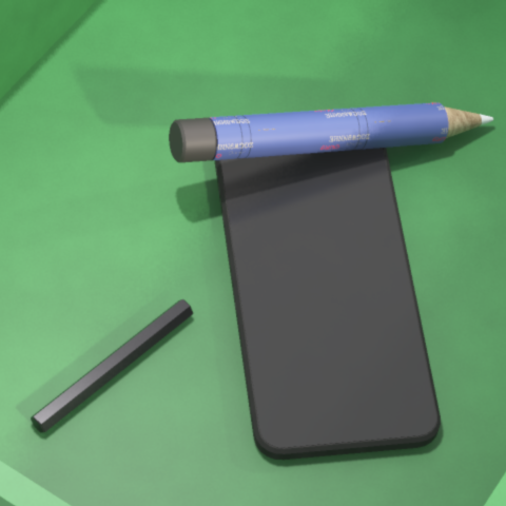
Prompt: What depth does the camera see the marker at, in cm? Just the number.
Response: 73.6

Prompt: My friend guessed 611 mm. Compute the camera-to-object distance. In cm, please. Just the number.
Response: 73.6

